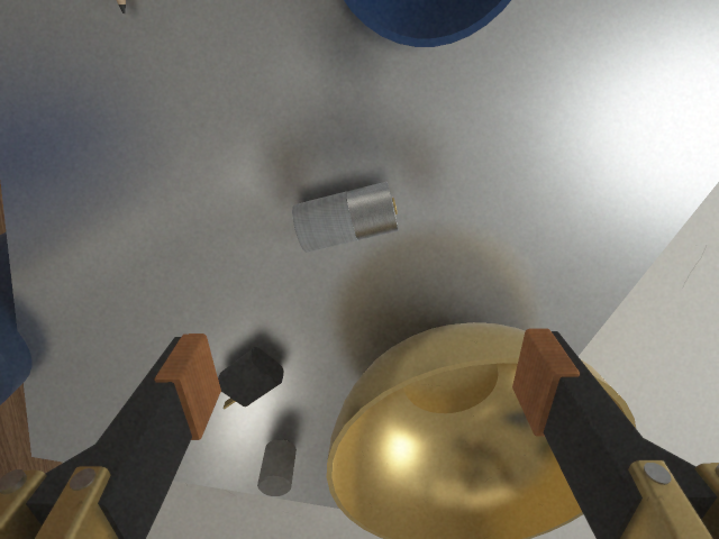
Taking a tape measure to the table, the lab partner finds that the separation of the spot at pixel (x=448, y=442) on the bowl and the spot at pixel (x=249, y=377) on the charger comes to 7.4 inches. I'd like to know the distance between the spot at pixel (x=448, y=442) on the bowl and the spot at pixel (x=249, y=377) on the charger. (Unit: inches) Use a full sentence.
Measured in 3D, the distance from the spot at pixel (x=448, y=442) on the bowl to the spot at pixel (x=249, y=377) on the charger is 7.4 inches.
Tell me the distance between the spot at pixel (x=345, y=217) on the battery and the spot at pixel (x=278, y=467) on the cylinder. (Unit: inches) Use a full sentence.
As the crow flies, the spot at pixel (x=345, y=217) on the battery to the spot at pixel (x=278, y=467) on the cylinder is 9.6 inches.
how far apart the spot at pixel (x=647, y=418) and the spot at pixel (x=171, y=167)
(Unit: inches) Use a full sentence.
From the spot at pixel (x=647, y=418) to the spot at pixel (x=171, y=167) it is 18 inches.
